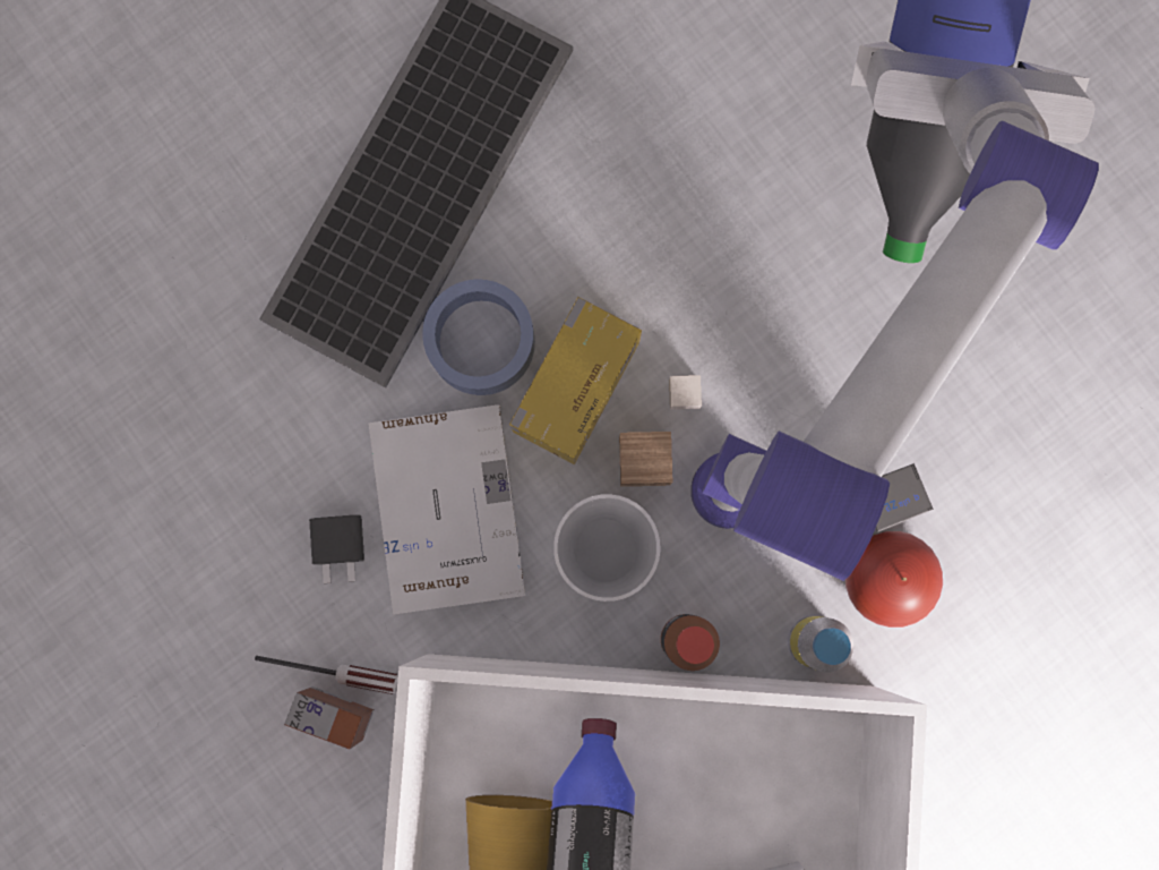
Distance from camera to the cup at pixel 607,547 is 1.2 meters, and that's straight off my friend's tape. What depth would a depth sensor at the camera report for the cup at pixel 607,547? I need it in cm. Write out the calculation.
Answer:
Depth: about 120.0 cm (from the question)
Answer: 120.0 cm
